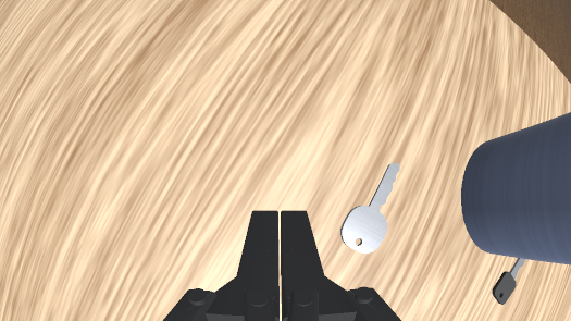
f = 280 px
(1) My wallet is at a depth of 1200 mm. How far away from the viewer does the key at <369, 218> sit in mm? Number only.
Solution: 141
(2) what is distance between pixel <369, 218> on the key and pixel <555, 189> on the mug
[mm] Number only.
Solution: 95
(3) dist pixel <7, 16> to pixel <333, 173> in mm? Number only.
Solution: 318
